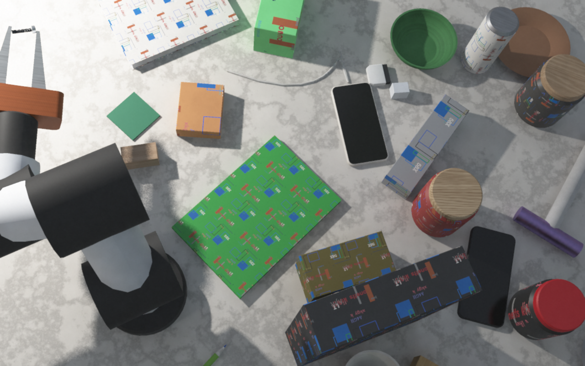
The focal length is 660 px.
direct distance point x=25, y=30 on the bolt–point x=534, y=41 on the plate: 84.4 centimetres
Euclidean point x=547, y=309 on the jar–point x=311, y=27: 59.8 centimetres
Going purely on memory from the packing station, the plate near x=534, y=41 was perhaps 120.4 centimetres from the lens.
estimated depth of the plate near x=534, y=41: 118.4 centimetres
